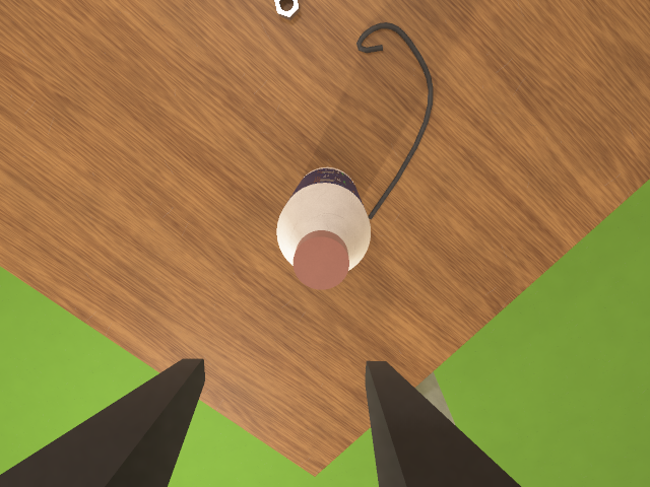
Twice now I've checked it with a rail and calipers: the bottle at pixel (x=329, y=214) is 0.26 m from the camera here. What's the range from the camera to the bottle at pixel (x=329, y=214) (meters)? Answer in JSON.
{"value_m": 0.26}
